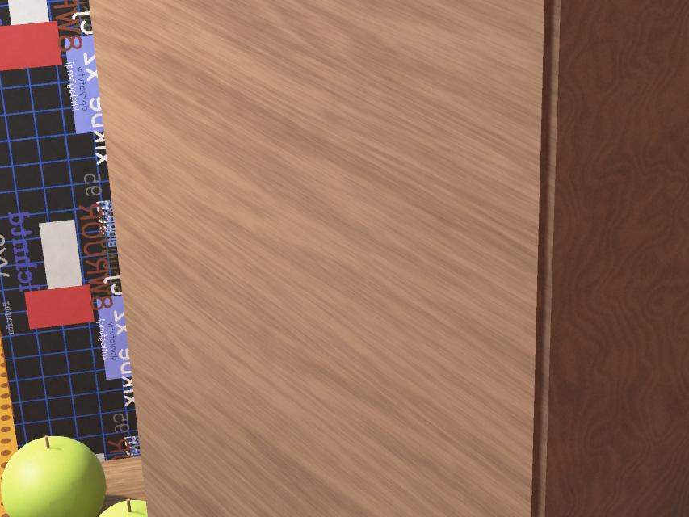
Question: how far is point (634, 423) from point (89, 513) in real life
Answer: 585 millimetres

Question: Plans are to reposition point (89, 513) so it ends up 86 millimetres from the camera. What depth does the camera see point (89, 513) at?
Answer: 1211 millimetres

